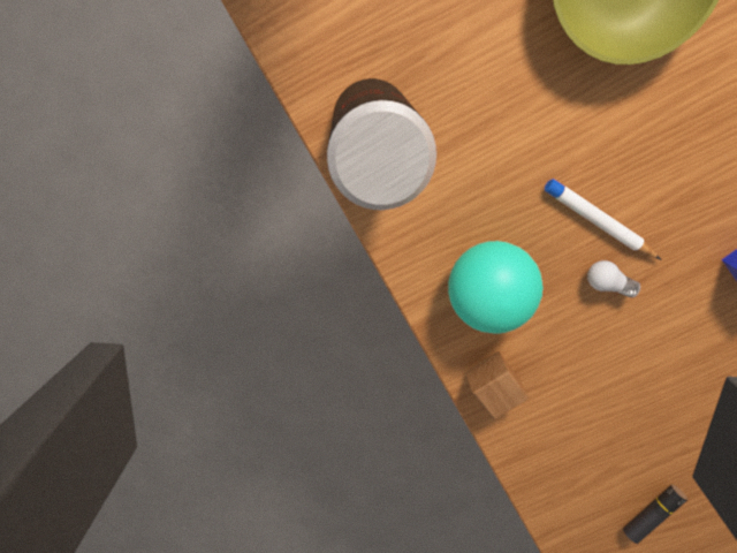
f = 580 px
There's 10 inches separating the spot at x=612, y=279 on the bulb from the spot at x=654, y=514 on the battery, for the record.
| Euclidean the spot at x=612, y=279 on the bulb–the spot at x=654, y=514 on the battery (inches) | 10 |
